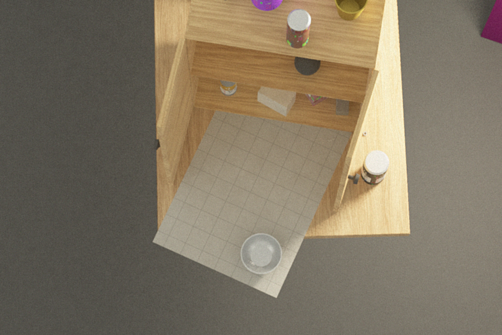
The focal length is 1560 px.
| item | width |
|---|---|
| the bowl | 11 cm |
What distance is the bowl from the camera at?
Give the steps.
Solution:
True span ≈ 11.0 cm (from the question)
Edges: (240, 253), (281, 253)
Apparent span = 281 - 240 = 41 px
Depth = focal length × true span / apparent span = 1560 × 11.0 / 41 = 418.5 cm
